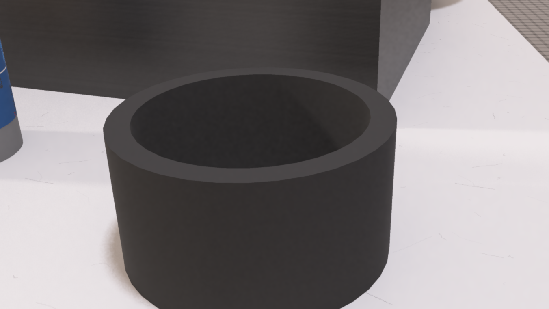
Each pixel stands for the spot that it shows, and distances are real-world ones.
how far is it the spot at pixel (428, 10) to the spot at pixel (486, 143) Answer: about 7.7 inches
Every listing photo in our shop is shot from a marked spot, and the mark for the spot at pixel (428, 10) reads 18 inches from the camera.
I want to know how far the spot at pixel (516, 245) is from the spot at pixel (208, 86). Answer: about 4.8 inches
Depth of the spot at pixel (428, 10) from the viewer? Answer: 18 inches
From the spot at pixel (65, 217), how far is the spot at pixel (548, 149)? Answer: about 8.1 inches
